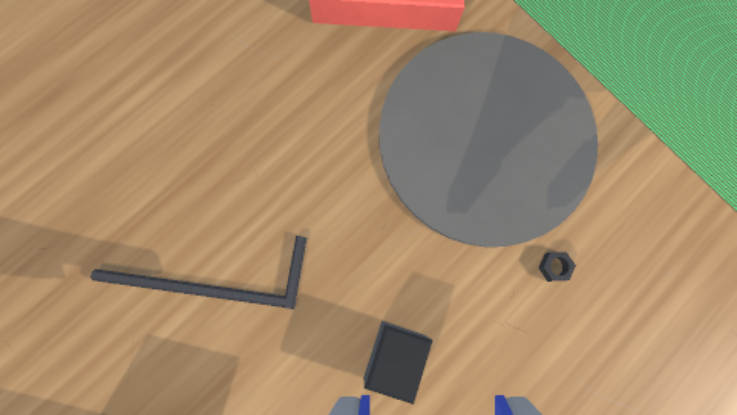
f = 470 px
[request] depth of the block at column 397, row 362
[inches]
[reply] 6.9 in
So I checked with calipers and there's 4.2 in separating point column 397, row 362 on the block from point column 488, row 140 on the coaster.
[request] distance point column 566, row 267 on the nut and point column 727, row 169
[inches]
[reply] 50.7 in
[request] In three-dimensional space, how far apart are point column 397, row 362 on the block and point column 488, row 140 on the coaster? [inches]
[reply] 4.2 in
